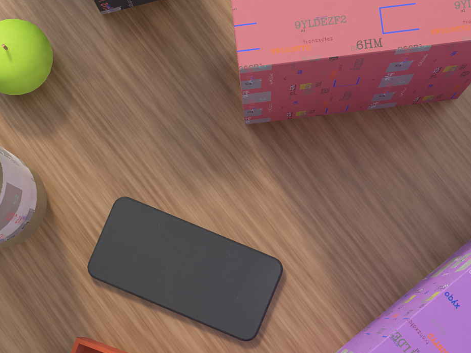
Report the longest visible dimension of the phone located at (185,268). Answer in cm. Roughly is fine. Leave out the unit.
15
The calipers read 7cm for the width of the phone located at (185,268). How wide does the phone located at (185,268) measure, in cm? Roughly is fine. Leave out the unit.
7
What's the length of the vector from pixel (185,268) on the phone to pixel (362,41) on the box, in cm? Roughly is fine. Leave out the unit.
26
